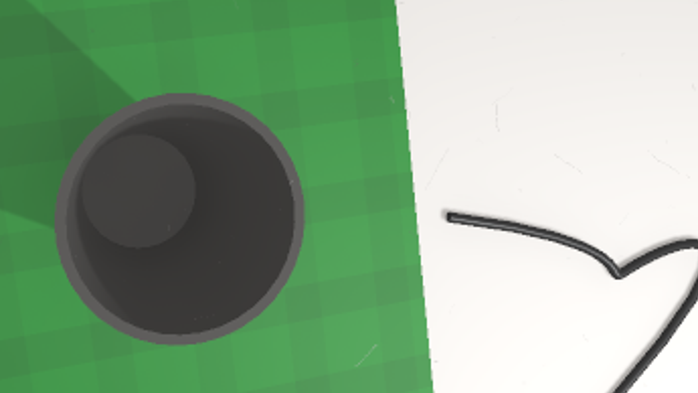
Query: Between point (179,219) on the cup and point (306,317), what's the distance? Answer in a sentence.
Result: Measured point to point, point (179,219) on the cup and point (306,317) are 6.7 centimeters apart.
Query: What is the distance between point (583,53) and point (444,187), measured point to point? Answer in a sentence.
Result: Measured in 3D, the distance from point (583,53) to point (444,187) is 8.6 centimeters.
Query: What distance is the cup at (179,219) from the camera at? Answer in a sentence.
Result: The camera is separated from the cup at (179,219) by 31.9 centimeters.
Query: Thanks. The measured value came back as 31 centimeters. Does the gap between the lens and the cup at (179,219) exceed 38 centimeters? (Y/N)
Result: N
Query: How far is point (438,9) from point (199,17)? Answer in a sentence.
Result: The straight-line distance between point (438,9) and point (199,17) is 9.7 centimeters.
